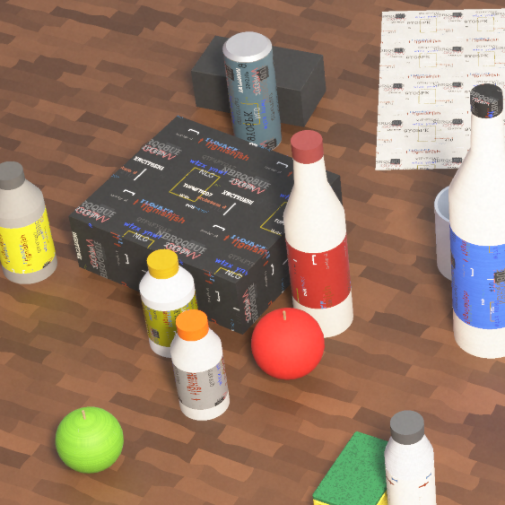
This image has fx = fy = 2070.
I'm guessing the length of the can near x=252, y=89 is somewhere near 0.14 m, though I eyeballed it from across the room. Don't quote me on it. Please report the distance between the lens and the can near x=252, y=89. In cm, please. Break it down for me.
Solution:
True size ≈ 12.6 cm
Endpoints: (245, 33), (258, 144)
Apparent size = √((258 - 245)² + (144 - 33)²) = 112 px
Distance = focal length · true size / apparent size = 2070 · 12.6 / 112 = 232.9 cm
